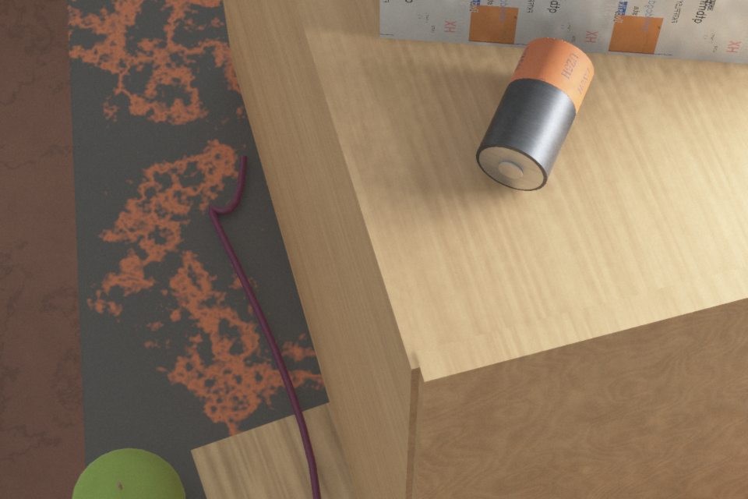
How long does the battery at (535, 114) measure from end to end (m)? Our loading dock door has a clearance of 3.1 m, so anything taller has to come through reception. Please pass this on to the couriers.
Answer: about 0.068 m
